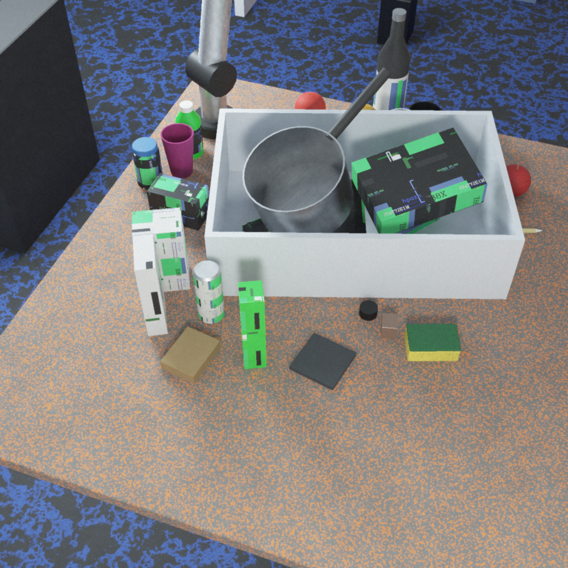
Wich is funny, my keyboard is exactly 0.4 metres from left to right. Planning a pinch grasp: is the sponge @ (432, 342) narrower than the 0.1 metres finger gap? Yep
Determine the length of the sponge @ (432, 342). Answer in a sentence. The true length of the sponge @ (432, 342), not its pixel size, is 0.1 metres.
